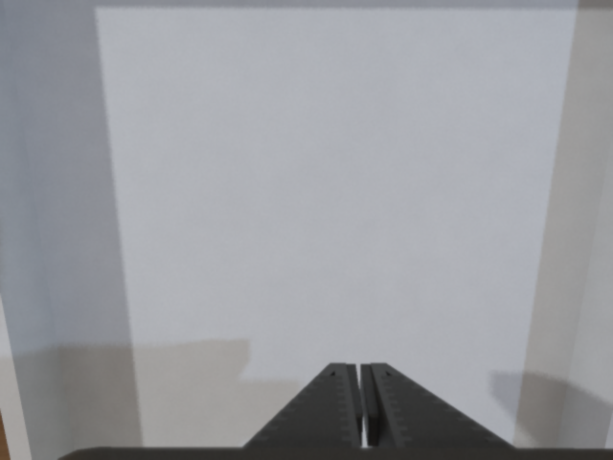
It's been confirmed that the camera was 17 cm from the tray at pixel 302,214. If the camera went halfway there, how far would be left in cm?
8.5 cm
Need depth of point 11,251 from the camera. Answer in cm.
15.5 cm
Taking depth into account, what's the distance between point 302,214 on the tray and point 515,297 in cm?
7.8 cm
